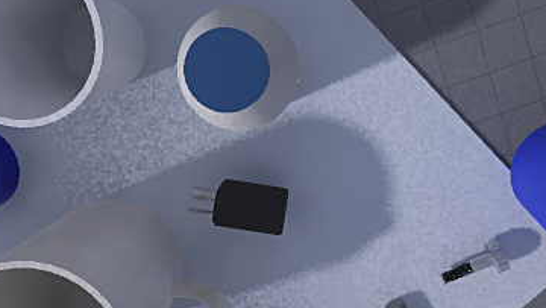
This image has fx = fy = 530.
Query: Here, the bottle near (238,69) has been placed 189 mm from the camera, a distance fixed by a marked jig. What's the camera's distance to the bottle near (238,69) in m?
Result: 0.189
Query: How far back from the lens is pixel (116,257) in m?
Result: 0.25
